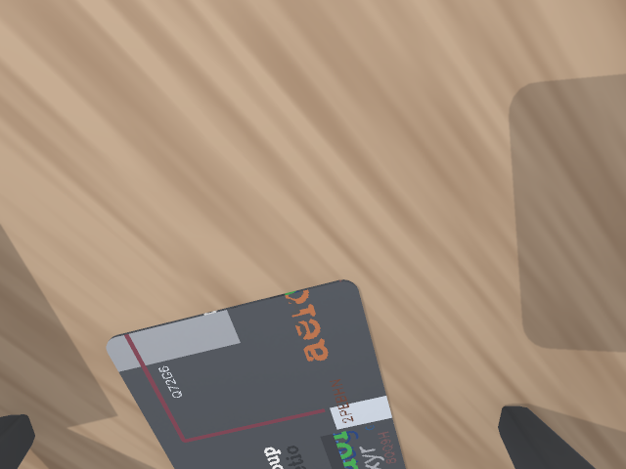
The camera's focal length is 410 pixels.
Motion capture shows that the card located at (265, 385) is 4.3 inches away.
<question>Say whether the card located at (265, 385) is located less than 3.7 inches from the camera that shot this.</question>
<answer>No.</answer>
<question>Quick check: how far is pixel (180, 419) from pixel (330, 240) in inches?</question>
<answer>Approximately 2.6 inches.</answer>
